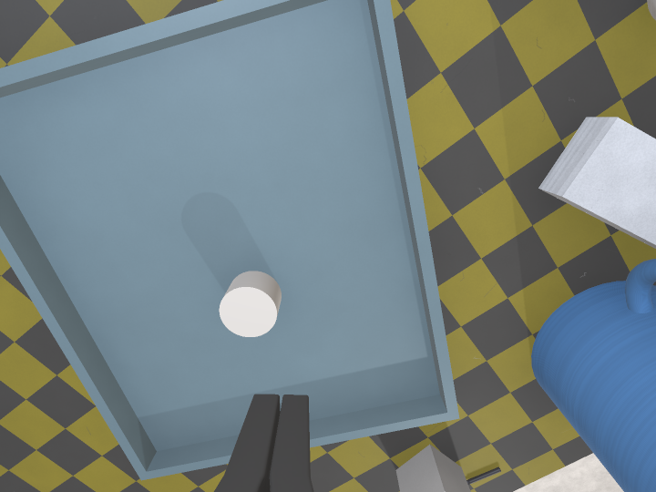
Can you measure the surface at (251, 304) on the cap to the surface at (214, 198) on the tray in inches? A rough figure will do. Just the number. 2
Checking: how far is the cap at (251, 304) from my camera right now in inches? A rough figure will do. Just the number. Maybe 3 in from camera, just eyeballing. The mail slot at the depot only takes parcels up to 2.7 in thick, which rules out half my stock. 7
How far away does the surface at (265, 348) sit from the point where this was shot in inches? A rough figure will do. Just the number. 8
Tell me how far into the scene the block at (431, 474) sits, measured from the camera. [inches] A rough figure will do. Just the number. 9
